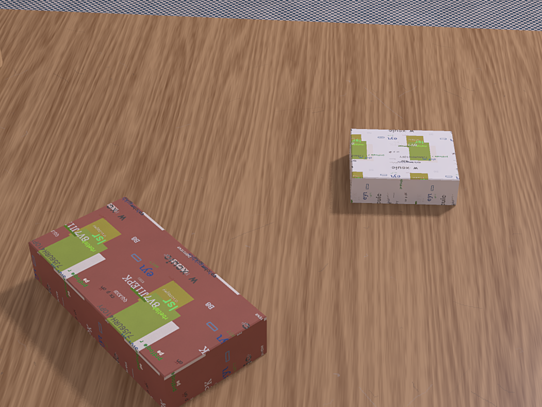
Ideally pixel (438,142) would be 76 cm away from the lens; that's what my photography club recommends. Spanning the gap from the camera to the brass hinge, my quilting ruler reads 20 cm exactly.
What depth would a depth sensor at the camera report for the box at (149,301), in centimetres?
75
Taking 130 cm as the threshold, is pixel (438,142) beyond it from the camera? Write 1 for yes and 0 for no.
0
